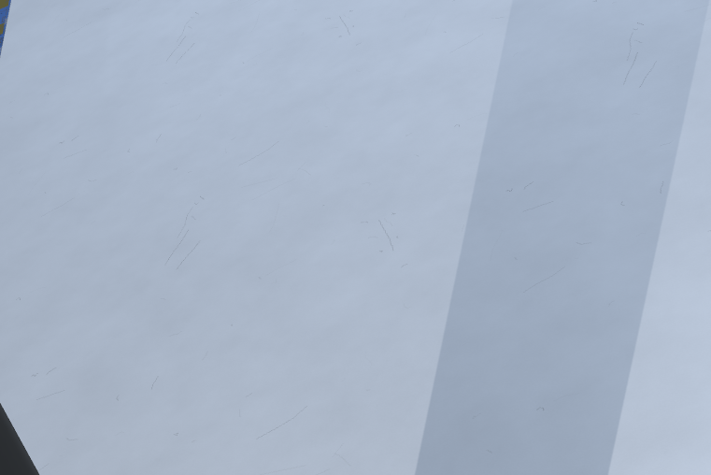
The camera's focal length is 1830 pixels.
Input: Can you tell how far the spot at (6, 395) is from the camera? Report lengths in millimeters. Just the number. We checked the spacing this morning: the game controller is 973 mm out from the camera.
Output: 1123
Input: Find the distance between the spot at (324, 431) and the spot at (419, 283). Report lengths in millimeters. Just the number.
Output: 123
